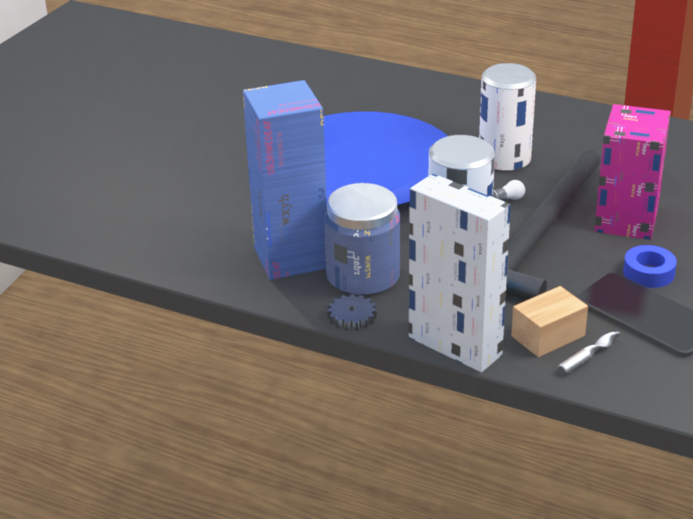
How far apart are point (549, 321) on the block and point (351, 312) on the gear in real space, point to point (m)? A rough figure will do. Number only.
0.2
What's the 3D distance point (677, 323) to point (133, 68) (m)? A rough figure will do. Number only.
0.9
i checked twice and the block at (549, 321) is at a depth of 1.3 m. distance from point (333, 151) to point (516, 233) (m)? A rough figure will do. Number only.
0.3
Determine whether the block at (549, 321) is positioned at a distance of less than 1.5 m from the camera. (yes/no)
yes
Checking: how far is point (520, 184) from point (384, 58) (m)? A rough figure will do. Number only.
1.9
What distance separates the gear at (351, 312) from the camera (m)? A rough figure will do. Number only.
1.4
